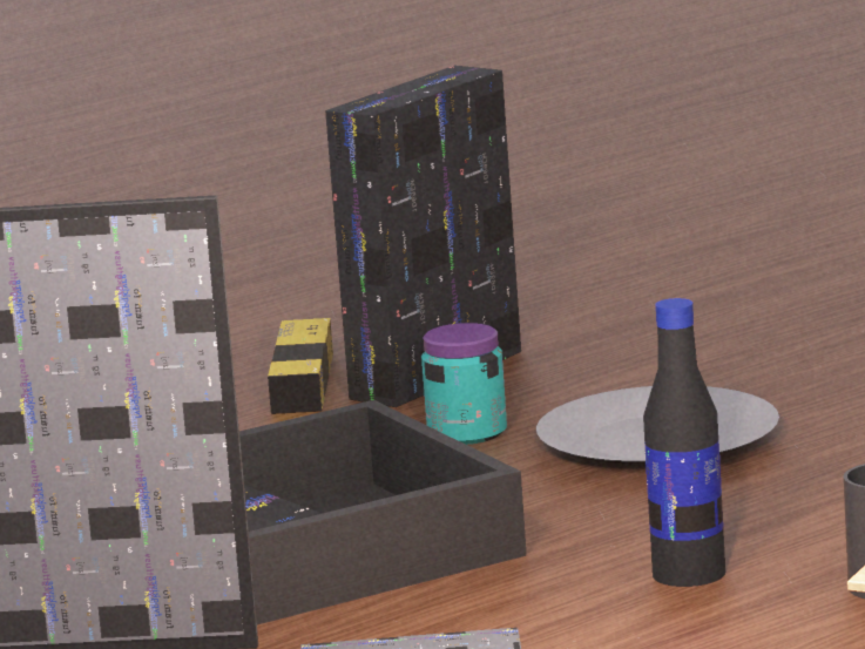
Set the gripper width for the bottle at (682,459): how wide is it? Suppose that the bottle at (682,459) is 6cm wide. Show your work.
Real span ≈ 6.0 cm, as given
There's nothing to calculate: the width is 6.0 cm.
